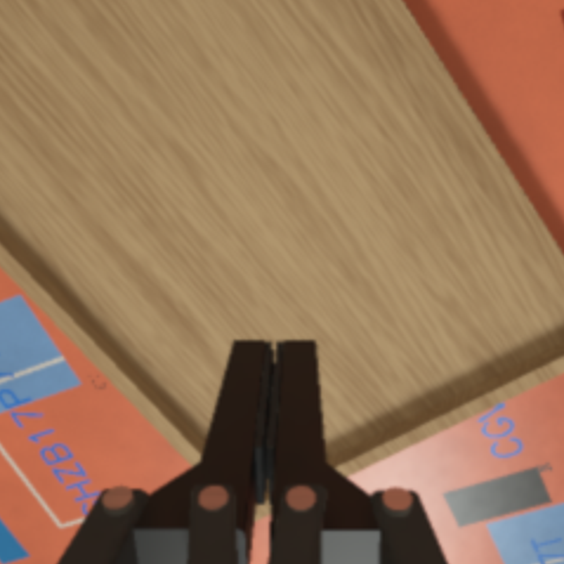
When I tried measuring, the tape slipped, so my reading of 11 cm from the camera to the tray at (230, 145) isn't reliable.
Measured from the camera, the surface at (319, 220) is 24.8 cm away.
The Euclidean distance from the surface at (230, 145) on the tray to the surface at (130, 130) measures 3.3 cm.
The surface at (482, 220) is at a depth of 24.3 cm.
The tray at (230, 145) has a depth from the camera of 23.6 cm.
